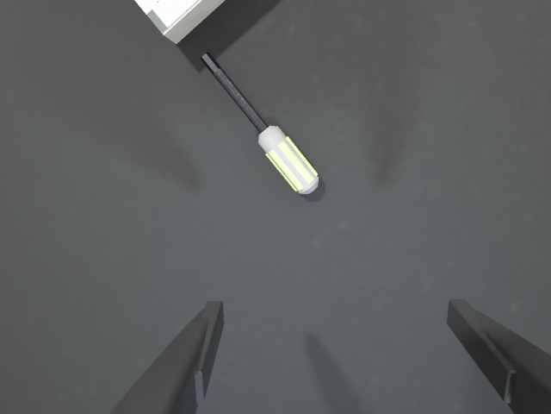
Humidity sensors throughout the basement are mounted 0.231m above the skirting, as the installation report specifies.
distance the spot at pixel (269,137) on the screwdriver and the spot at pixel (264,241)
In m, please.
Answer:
Roughly 0.061m in a straight line.
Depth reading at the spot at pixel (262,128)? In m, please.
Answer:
That's 0.21m.
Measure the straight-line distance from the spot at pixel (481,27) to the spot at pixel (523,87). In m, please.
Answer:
About 0.039m, straight-line.
